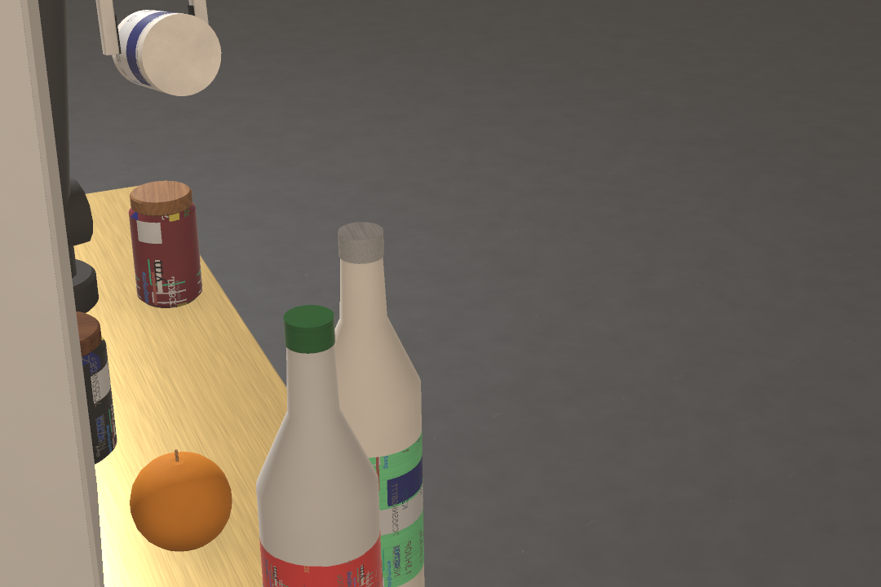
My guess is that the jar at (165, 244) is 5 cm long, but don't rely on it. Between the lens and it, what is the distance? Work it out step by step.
True size ≈ 13.0 cm
Endpoints: (159, 181), (170, 307)
Apparent size = √((170 - 159)² + (307 - 181)²) = 126 px
Focal length ≈ 1590 px
Distance from the camera = focal length × true size / apparent size = 1590 × 13.0 / 126 = 164.0 cm
